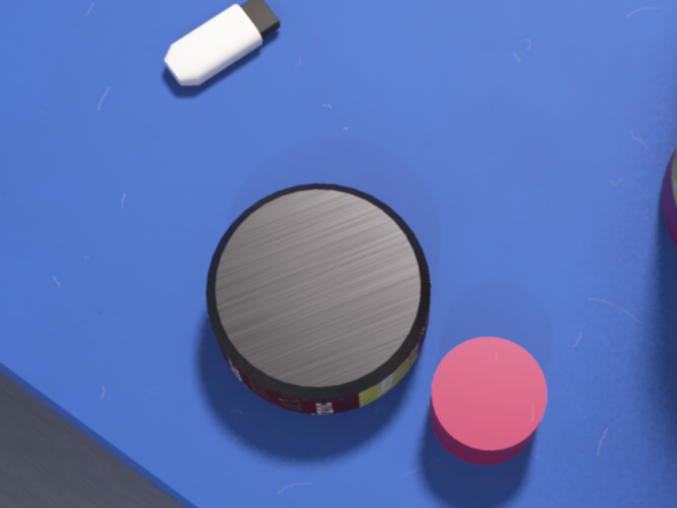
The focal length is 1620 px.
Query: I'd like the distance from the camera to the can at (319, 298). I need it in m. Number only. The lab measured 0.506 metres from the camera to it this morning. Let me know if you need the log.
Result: 0.506
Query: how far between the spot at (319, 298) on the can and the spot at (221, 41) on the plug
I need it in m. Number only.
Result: 0.105
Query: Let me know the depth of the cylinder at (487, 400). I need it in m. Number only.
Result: 0.497
